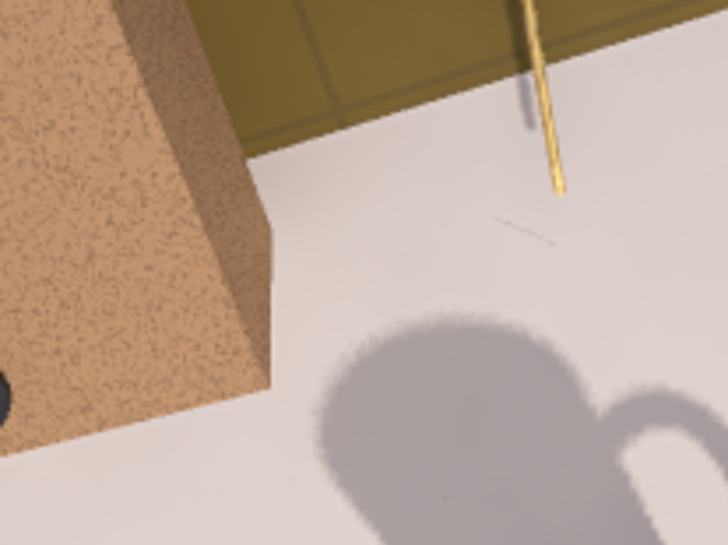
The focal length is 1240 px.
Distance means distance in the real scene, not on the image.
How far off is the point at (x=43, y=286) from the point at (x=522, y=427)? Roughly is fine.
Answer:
approximately 19 cm
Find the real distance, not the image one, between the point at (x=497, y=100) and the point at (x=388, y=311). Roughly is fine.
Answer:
approximately 8 cm
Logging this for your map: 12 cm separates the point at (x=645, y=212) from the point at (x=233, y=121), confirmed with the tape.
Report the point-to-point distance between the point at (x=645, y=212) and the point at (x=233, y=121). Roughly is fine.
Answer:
12 cm
